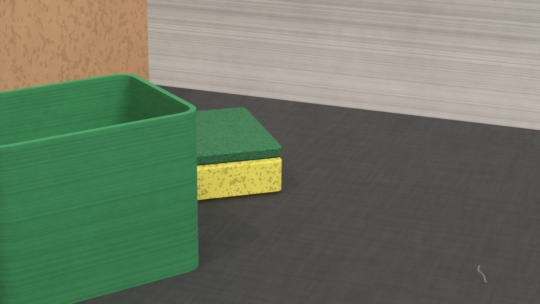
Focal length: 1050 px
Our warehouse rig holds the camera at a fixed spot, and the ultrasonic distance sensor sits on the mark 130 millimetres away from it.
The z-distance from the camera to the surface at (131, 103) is 480 millimetres.
